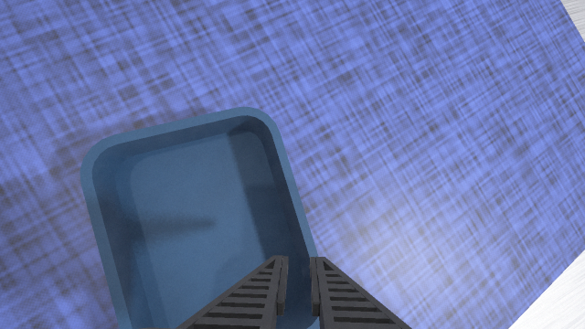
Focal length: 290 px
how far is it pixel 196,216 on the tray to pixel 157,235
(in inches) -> My estimate is 0.8 inches.
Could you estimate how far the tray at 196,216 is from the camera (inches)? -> Approximately 6.3 inches.
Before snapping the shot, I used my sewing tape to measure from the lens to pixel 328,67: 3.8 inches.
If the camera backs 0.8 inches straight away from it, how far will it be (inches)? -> That would be 4.6 inches.
